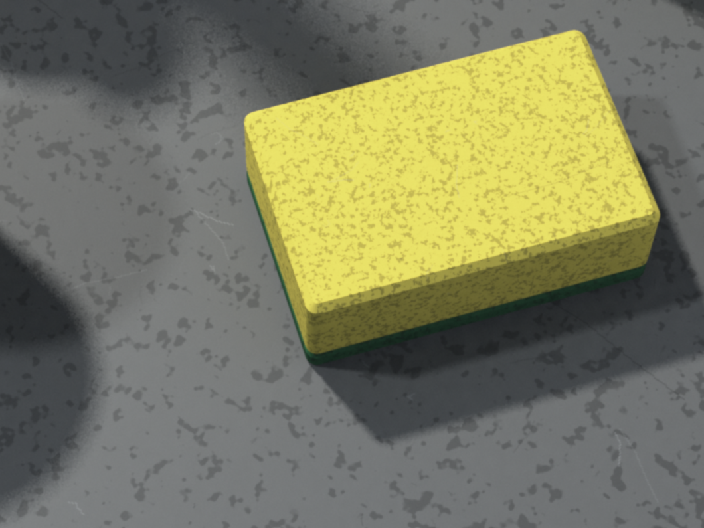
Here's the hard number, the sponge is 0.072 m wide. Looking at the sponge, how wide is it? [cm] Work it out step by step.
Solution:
True size: about 7.2 cm (from the question)
No estimate is needed, so the answer is 7.2 cm.
